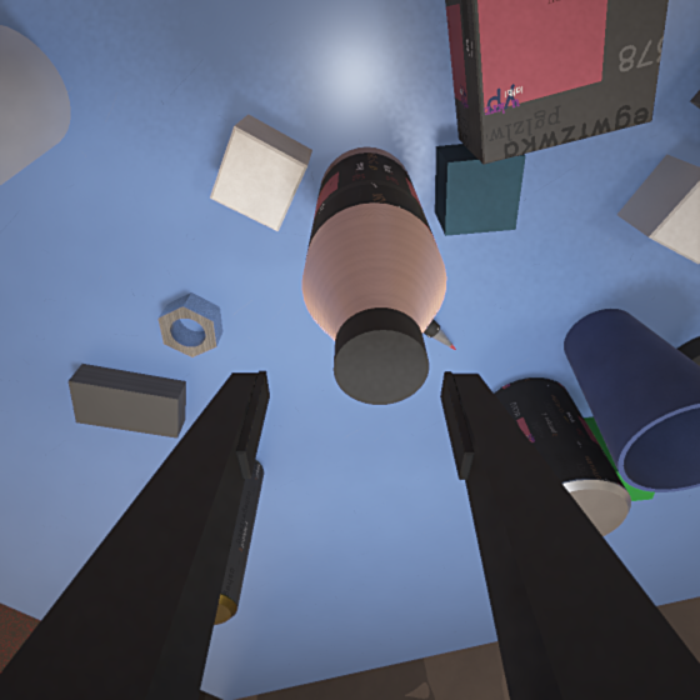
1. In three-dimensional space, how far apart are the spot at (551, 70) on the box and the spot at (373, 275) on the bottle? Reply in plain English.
Somewhere around 126 millimeters.
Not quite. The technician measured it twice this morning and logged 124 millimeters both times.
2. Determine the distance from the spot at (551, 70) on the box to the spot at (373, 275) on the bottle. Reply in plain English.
The stated value is 124 millimeters.
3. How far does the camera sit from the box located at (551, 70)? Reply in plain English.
It's 182 millimeters away.
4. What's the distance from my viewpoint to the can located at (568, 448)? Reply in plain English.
That's 292 millimeters.
